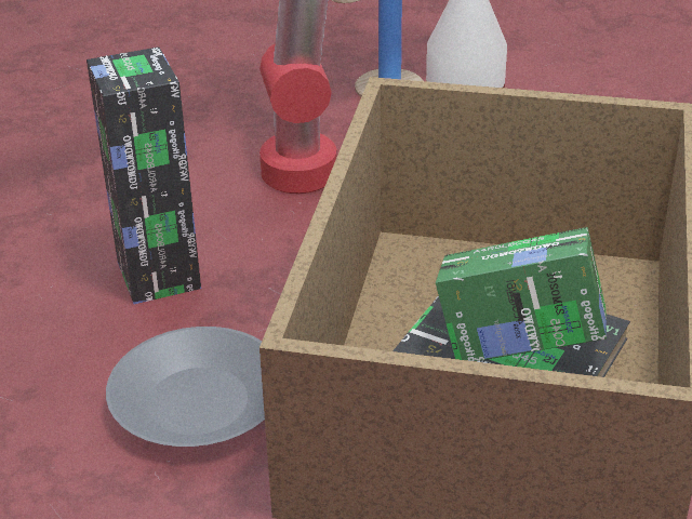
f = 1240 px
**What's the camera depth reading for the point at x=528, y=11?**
Close to 1669 mm.

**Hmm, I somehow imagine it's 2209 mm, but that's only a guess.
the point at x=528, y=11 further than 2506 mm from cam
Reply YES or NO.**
NO.

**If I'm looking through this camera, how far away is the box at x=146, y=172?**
Somewhere near 1088 mm.

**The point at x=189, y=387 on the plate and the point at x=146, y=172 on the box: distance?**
About 193 mm.

